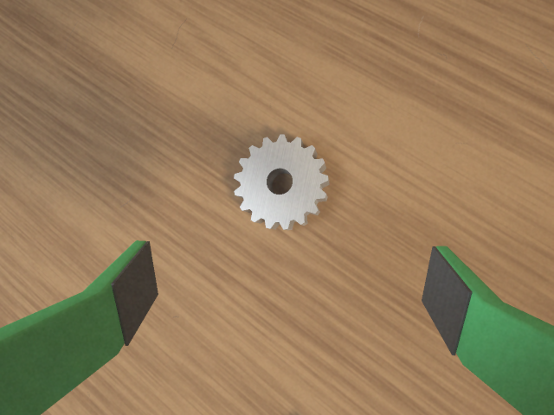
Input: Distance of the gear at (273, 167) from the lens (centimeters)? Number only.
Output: 19.2
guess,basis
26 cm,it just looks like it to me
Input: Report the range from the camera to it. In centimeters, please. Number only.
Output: 19.2
